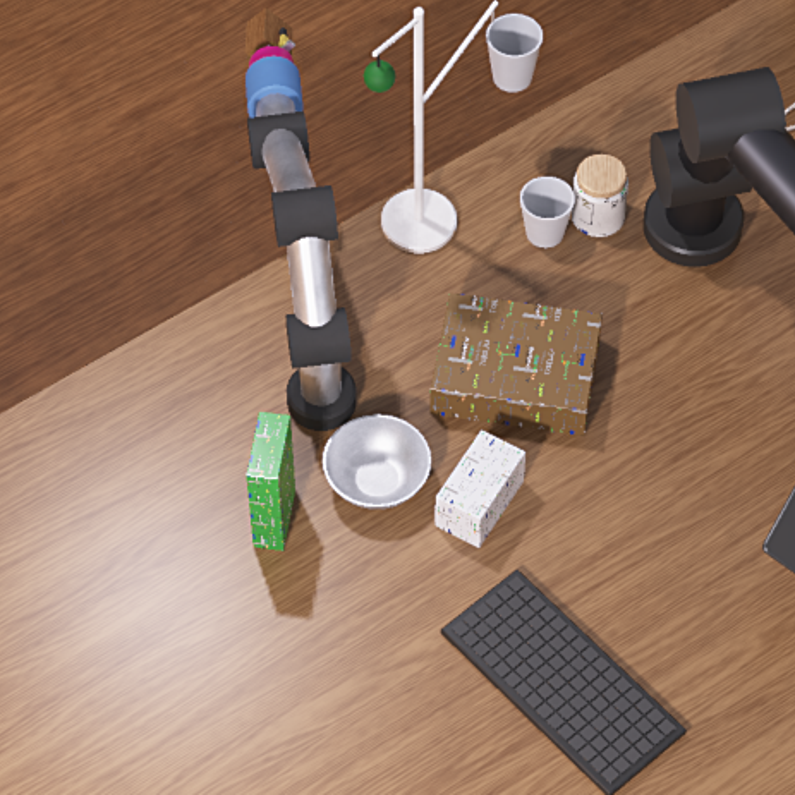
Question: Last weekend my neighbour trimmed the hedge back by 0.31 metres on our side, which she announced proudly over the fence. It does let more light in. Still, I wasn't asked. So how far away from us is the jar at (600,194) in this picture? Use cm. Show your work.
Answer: Physical span: about 7.1 cm
Endpoints: (573, 194), (626, 197)
Apparent span = sqrt((626 - 573)^2 + (197 - 194)^2) = 53 px
Focal length: about 2850 px
Depth = focal length * physical span / apparent span = 2850 * 7.1 / 53 = 381.8 cm
